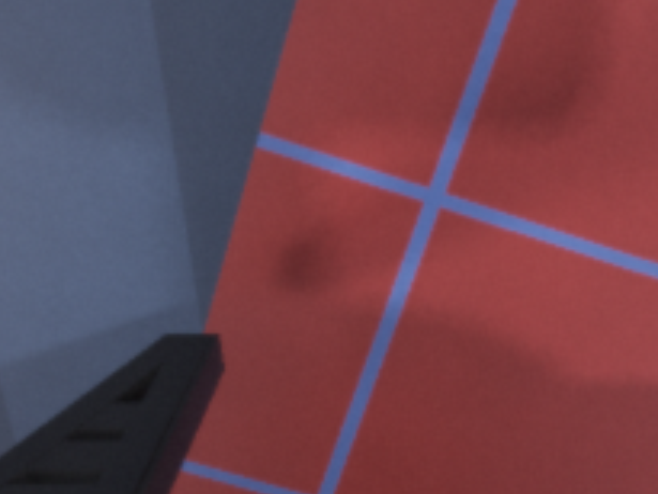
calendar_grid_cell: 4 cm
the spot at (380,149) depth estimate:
10.6 cm.
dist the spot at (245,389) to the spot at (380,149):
3.4 cm.
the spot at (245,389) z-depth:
12.5 cm.
